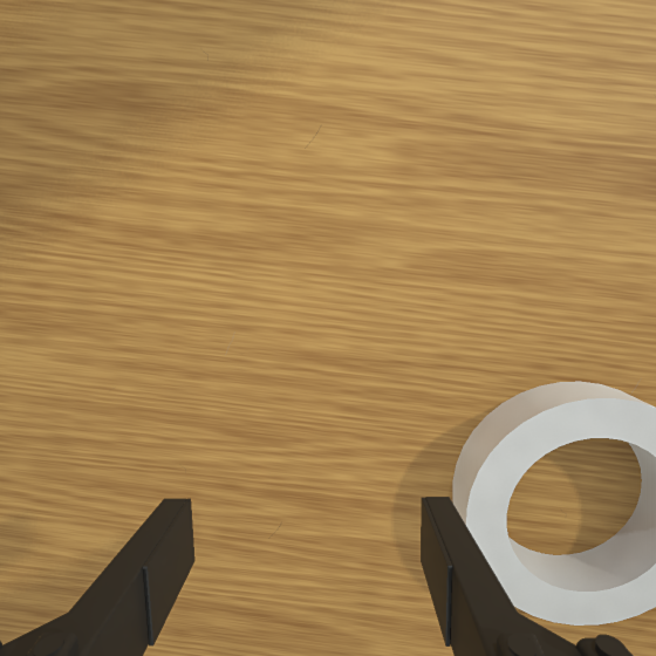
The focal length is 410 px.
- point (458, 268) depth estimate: 0.193 m
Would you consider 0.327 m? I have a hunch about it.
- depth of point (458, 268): 0.193 m
